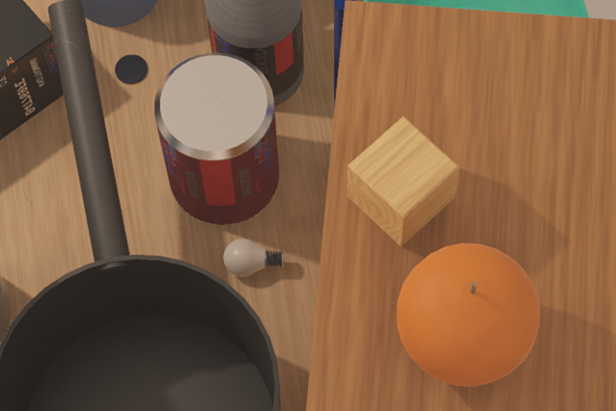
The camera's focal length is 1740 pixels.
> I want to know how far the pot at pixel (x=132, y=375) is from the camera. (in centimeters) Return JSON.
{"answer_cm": 110.9}
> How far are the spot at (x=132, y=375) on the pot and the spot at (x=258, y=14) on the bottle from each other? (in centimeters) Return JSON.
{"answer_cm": 24.3}
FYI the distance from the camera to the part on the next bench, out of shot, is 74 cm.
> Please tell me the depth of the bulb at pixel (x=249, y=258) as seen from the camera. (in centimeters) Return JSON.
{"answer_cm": 112}
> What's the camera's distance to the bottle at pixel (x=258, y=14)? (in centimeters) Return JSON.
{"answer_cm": 108.8}
